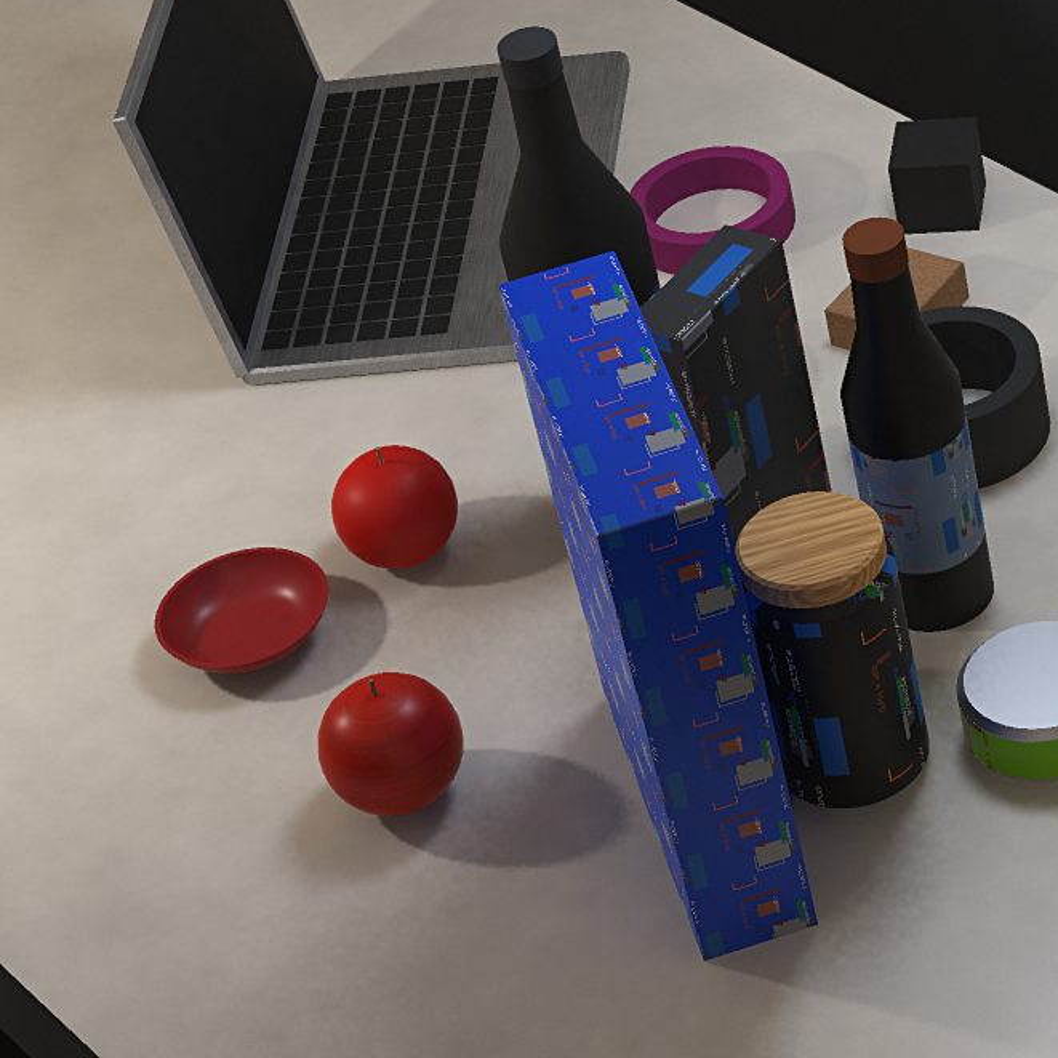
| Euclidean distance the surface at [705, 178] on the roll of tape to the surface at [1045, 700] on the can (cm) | 55 |
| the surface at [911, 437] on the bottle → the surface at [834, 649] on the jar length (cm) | 13 |
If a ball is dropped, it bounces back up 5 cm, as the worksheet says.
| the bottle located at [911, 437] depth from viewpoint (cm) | 185 |
